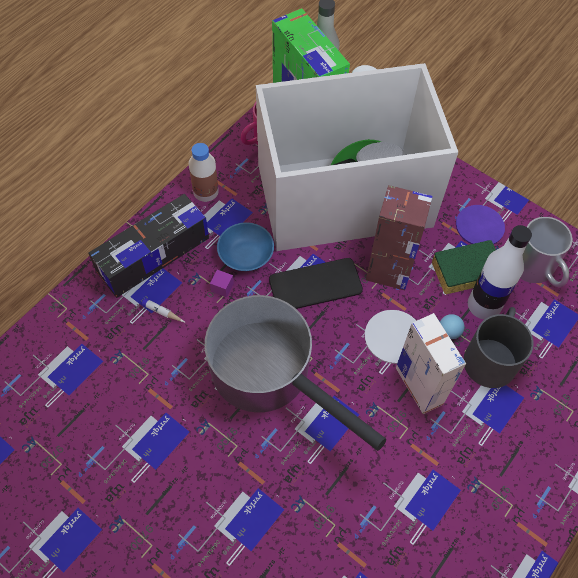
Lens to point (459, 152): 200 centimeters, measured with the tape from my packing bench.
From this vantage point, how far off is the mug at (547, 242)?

114.3 centimeters

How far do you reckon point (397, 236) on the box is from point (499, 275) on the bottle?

14.5 centimeters

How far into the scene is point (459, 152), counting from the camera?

200 centimeters

